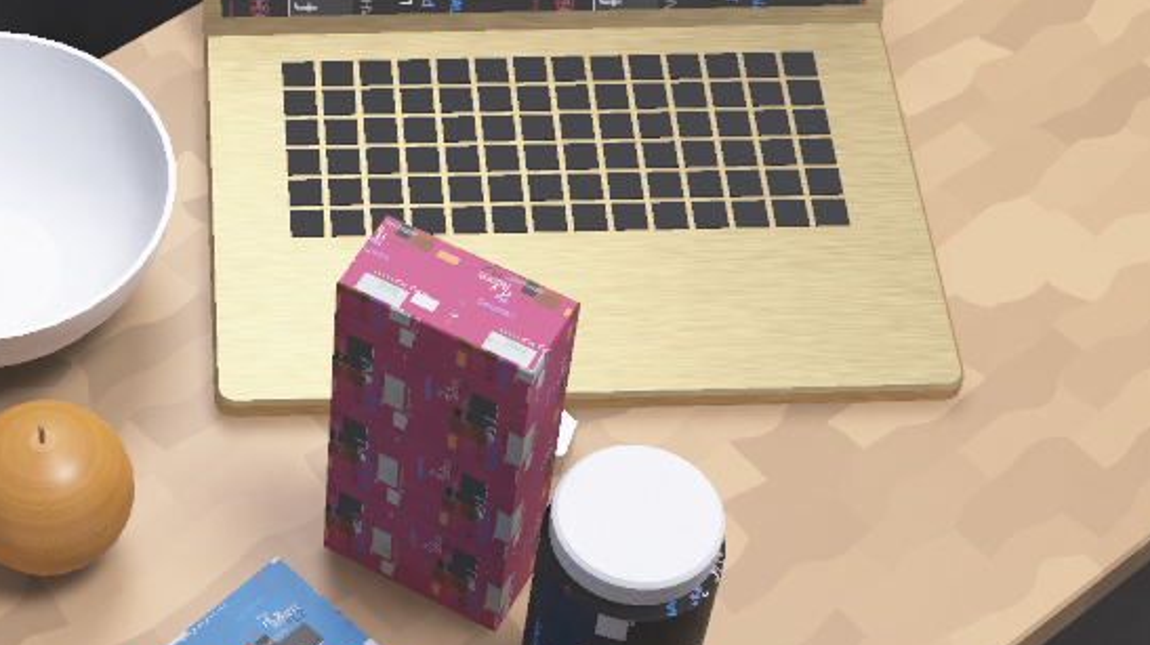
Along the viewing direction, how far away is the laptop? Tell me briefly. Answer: Roughly 136 centimetres.
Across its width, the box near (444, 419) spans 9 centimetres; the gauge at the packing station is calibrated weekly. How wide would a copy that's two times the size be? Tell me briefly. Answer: It works out to 18 centimetres.
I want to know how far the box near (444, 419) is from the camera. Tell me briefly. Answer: 104.8 centimetres.
